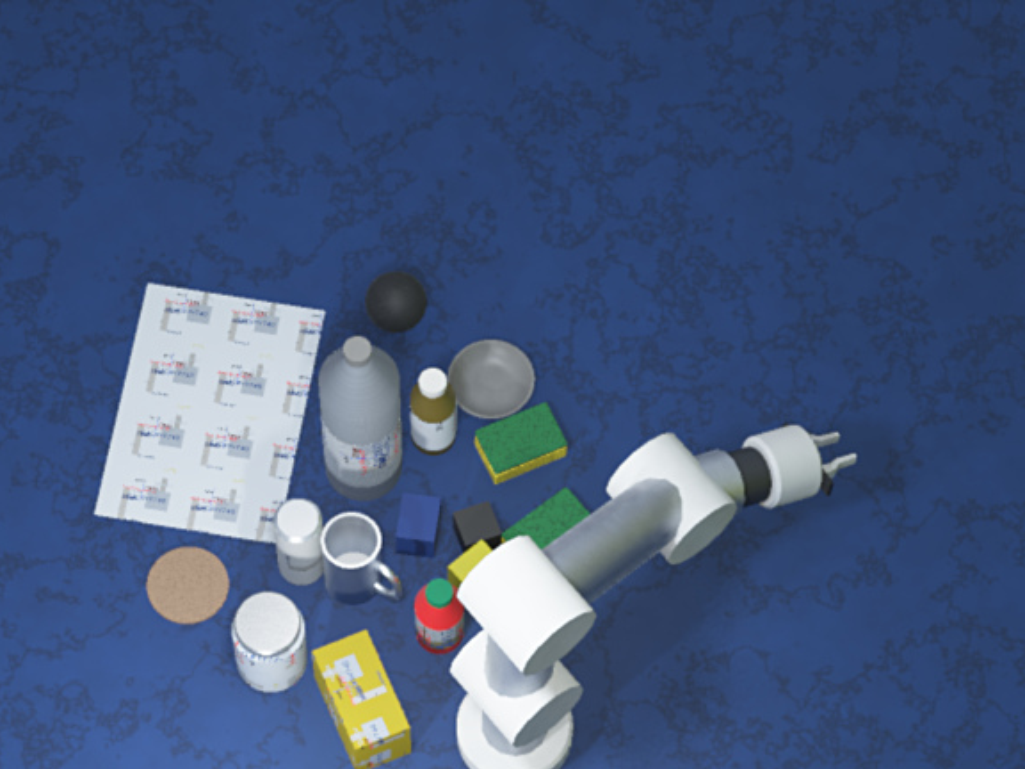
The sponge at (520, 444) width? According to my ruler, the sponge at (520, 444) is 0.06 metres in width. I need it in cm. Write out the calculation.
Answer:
Actual size ≈ 6.0 cm (given)
There's nothing to calculate: the width is 6.0 cm.
